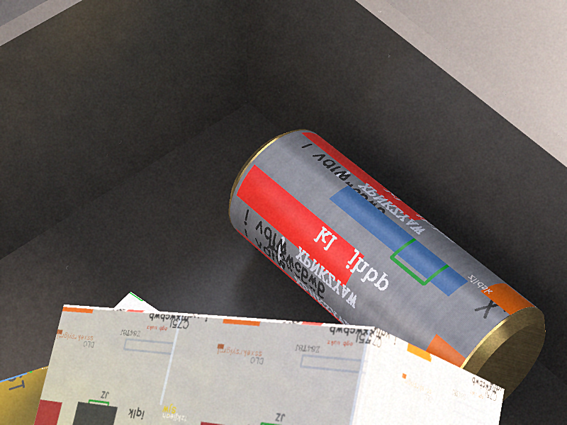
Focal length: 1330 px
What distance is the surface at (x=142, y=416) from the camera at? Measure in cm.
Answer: 38.8cm
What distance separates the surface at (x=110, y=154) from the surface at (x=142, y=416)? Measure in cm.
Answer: 21.8cm
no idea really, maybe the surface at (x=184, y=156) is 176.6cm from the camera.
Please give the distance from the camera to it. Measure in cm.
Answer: 61.4cm
